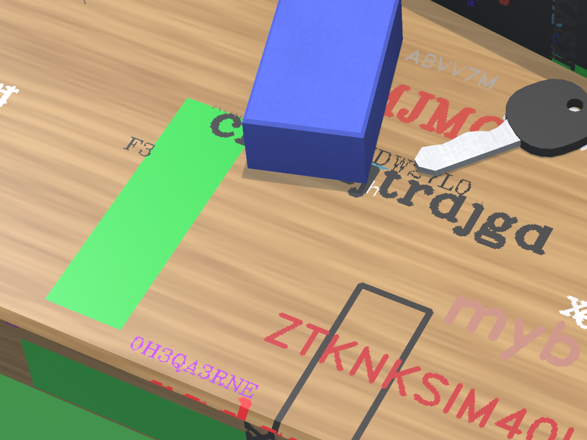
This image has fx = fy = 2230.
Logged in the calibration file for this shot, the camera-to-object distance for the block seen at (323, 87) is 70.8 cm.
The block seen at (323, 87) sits 70.8 cm from the camera.
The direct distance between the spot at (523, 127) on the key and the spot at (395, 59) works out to 5.1 cm.
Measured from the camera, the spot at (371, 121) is 70.7 cm away.
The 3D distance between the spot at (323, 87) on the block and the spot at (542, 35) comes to 7.9 cm.
